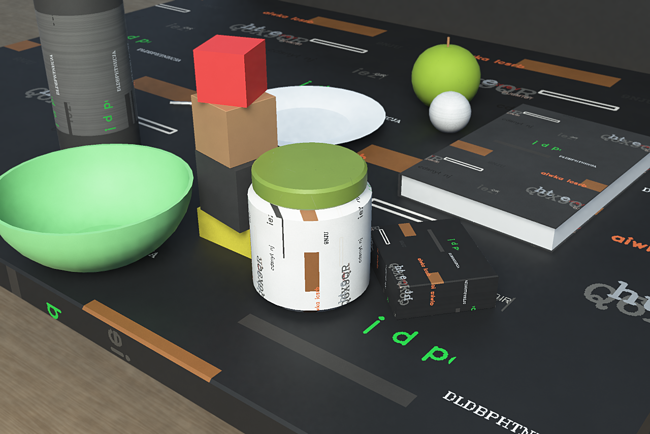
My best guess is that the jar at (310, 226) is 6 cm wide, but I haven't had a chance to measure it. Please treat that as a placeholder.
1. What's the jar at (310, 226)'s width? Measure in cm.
8.2 centimeters
